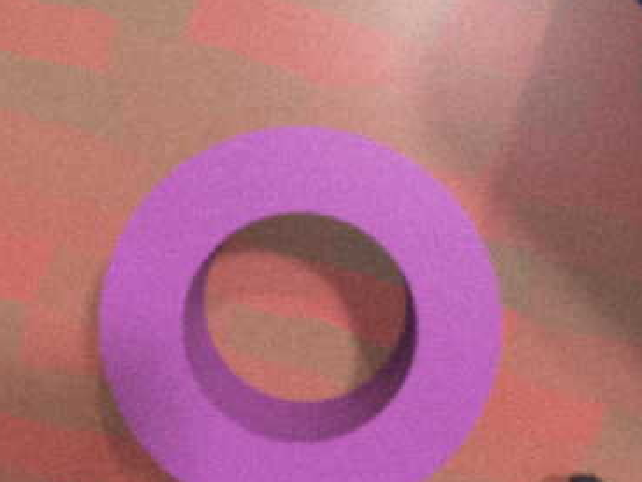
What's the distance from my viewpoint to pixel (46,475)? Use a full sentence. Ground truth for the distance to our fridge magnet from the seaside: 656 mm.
Relative to the camera, pixel (46,475) sits at a depth of 133 mm.
